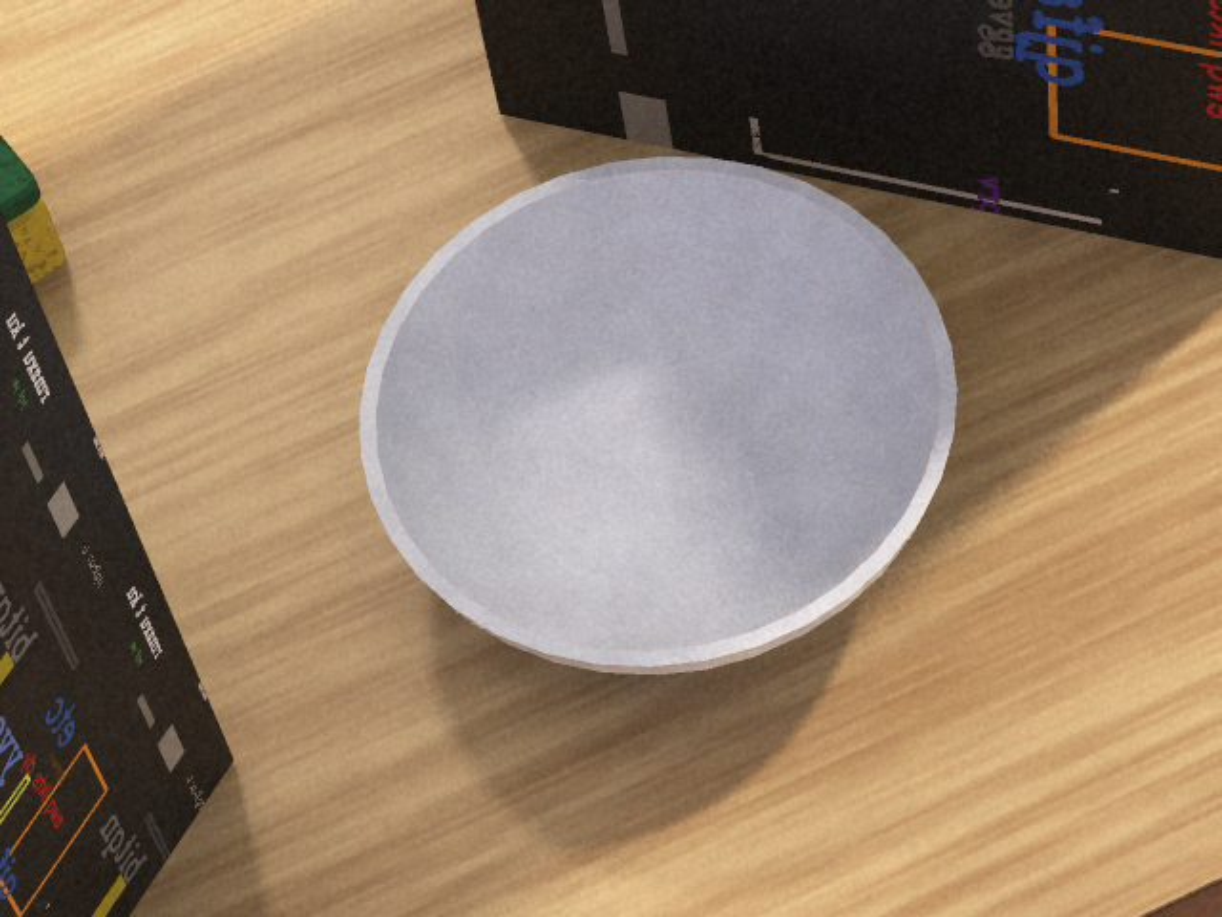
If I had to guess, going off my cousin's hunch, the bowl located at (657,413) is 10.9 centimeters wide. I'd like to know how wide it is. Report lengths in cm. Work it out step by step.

Depth ≈ 68.8 cm
Endpoints: (359, 415), (953, 415)
Size in pixels = 953 - 359 = 594 px
Focal length ≈ 3880 px
Physical size = depth * size in pixels / focal length = 68.8 * 594 / 3880 = 10.5 cm
